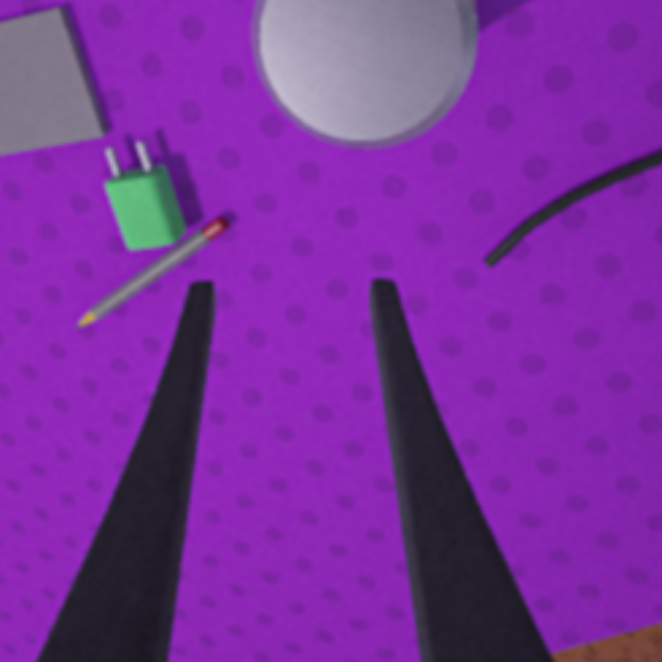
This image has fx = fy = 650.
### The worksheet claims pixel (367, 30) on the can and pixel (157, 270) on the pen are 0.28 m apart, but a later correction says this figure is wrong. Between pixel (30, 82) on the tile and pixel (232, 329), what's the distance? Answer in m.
0.178

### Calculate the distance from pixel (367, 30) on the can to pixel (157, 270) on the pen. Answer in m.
0.234

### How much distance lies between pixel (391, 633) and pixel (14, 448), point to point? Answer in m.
0.293

